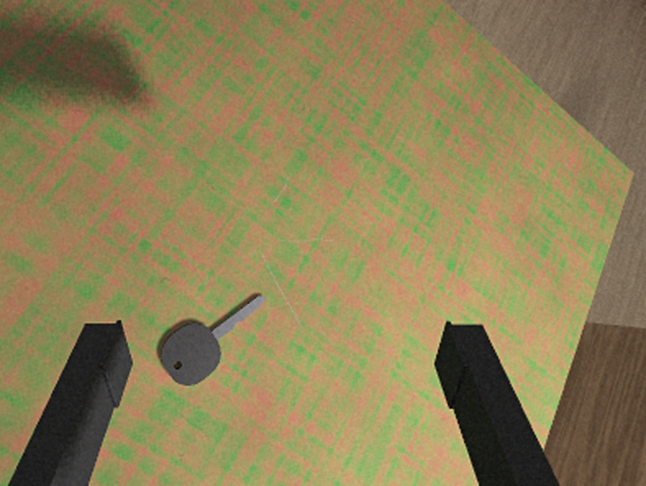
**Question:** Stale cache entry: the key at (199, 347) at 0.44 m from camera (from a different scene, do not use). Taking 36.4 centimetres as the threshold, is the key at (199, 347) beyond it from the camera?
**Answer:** no

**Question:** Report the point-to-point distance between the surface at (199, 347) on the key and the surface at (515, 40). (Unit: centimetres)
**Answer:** 163

